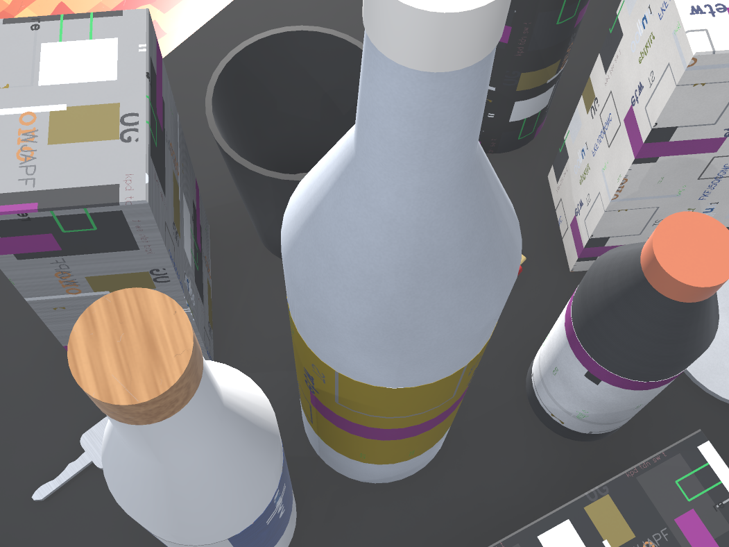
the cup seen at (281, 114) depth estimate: 45 centimeters
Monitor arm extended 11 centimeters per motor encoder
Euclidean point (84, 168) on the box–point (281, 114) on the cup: 17 centimeters
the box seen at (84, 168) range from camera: 29 centimeters
